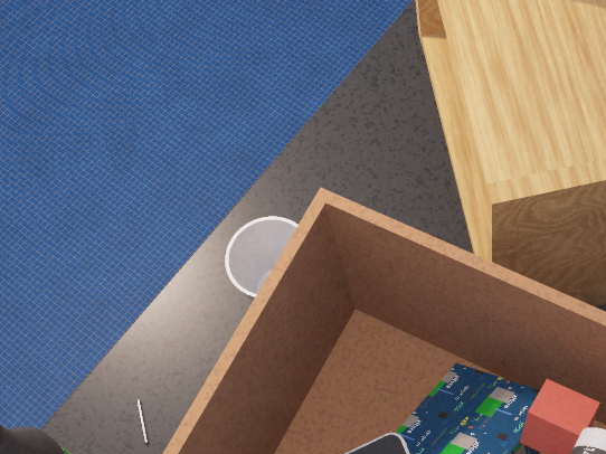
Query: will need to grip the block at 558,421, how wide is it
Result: 3.9 centimetres
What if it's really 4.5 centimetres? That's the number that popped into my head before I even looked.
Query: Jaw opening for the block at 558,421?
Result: 3.9 centimetres
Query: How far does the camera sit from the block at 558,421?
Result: 88.3 centimetres
